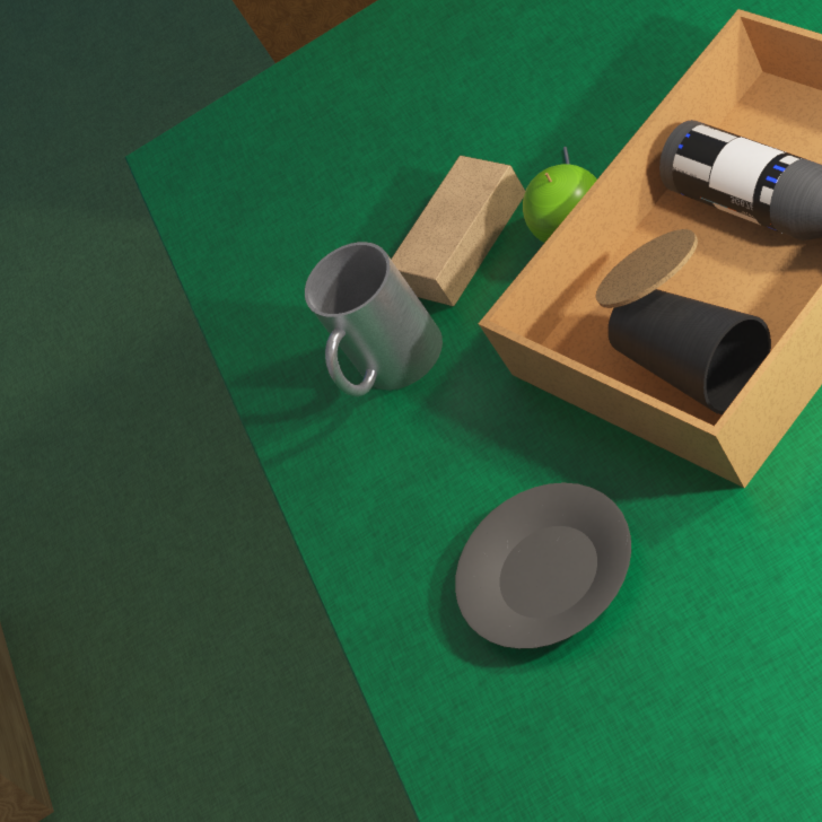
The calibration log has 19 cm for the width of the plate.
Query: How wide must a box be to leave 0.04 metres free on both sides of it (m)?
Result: 0.27
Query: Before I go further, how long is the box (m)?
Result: 0.19
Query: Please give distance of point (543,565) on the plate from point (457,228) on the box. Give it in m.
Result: 0.47
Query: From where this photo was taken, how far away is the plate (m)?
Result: 1.98
